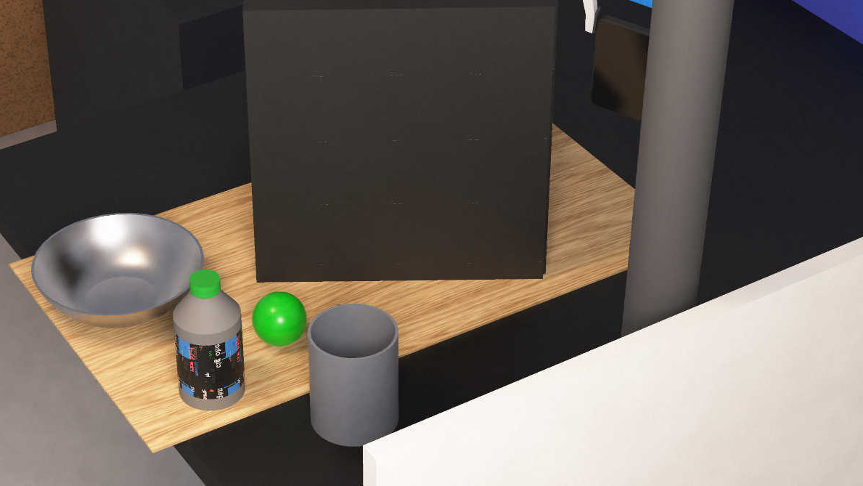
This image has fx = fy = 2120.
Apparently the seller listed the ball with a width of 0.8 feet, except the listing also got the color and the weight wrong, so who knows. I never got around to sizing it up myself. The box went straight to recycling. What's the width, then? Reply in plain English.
The width of the ball is 0.2 feet.

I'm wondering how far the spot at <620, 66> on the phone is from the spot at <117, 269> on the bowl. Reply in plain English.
Straight-line distance, the spot at <117, 269> on the bowl to the spot at <620, 66> on the phone: 1.9 feet.

